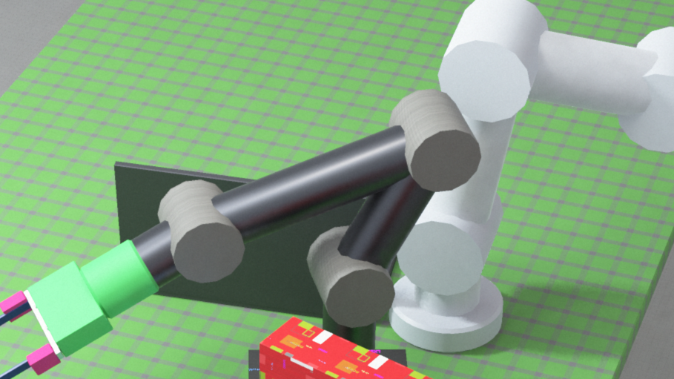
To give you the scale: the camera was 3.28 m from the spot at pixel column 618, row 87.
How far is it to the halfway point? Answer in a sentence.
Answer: That would be 1.64 m.
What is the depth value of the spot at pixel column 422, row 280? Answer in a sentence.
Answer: Measured from the camera, the spot at pixel column 422, row 280 is 3.39 m away.
